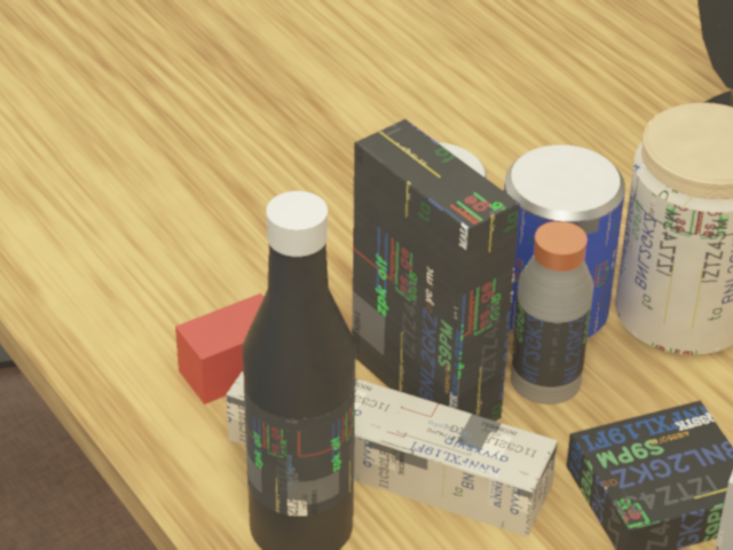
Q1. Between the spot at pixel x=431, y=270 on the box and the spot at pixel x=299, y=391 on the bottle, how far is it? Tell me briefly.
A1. 13.5 cm

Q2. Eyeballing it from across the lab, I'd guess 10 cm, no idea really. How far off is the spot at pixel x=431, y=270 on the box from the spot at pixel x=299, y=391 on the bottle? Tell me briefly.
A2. About 13.5 cm, straight-line.

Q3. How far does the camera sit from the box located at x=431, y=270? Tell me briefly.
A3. About 105 cm from the camera.

